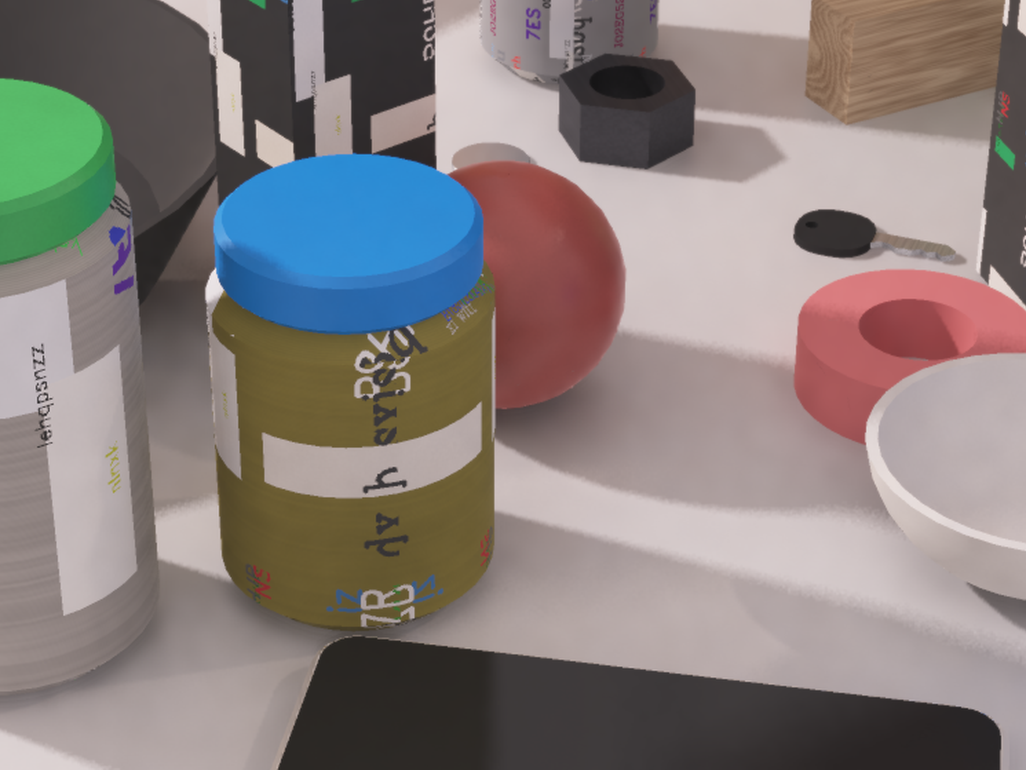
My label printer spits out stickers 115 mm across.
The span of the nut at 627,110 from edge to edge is 42 mm.
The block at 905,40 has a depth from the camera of 861 mm.
